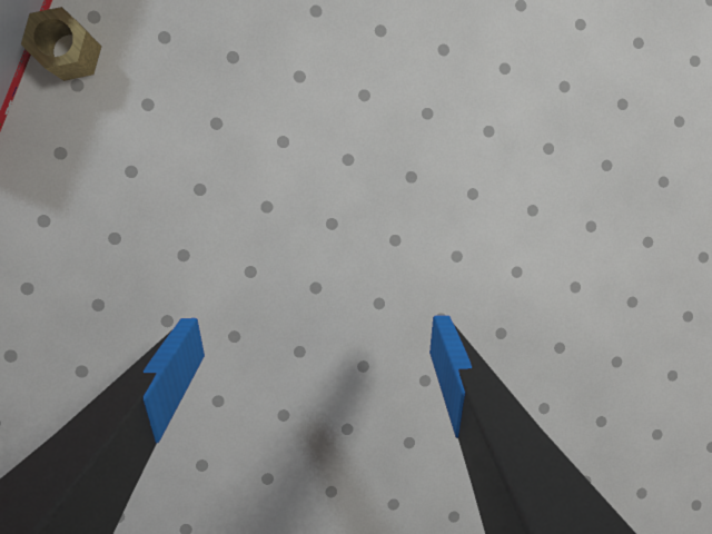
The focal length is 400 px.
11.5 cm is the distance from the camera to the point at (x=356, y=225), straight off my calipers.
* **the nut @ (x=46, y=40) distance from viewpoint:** 10.4 cm
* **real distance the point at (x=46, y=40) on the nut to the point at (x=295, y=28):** 6.5 cm
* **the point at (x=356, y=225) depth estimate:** 11.5 cm
